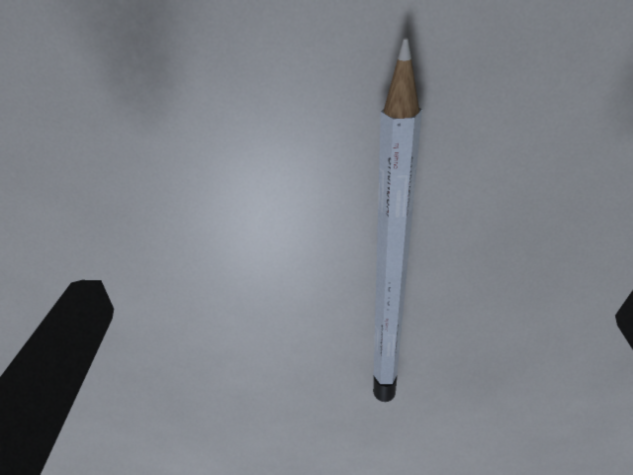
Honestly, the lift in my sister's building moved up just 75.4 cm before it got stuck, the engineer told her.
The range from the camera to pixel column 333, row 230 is 12.7 cm.
